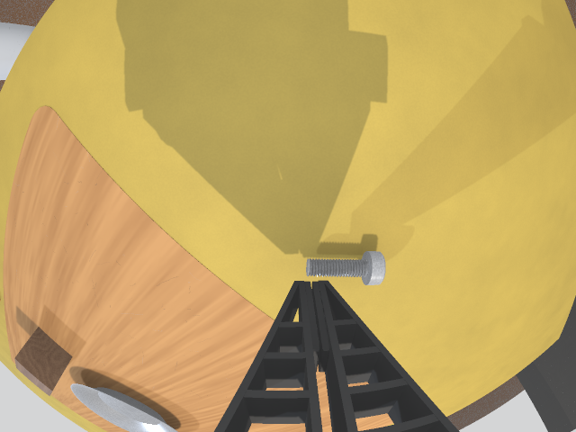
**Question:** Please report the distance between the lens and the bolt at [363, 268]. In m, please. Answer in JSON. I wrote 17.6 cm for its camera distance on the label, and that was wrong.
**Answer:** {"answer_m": 0.105}

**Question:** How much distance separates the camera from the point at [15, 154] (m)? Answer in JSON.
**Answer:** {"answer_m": 0.087}

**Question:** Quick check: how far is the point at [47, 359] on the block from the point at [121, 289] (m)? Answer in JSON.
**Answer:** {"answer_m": 0.166}

